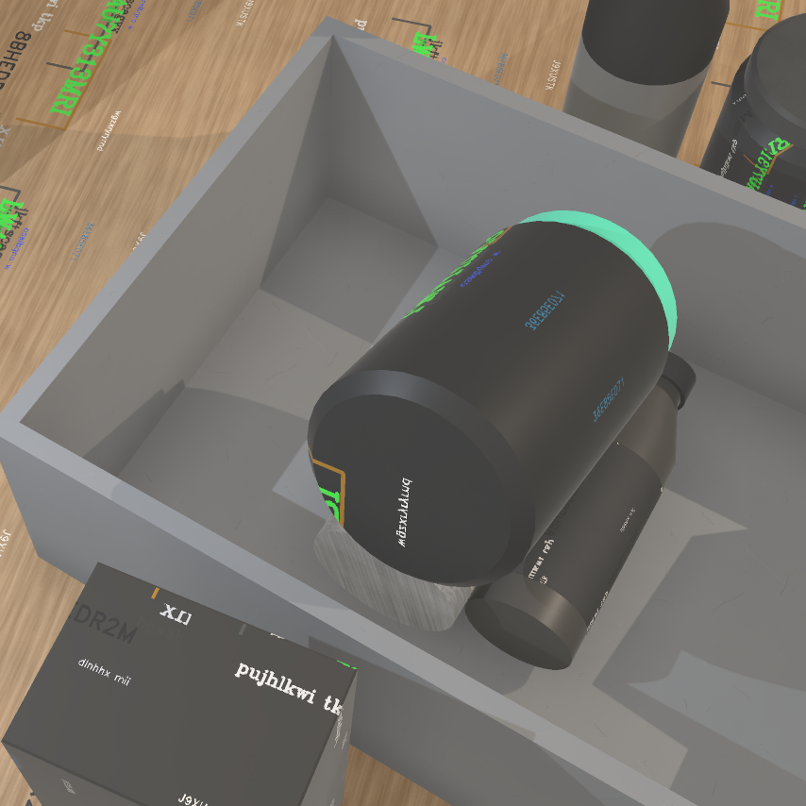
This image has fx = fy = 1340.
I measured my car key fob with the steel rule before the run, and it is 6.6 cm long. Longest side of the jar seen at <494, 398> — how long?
~16.2 cm.
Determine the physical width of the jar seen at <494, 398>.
~8.5 cm.
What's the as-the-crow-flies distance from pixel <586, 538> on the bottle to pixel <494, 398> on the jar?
~14.8 cm.
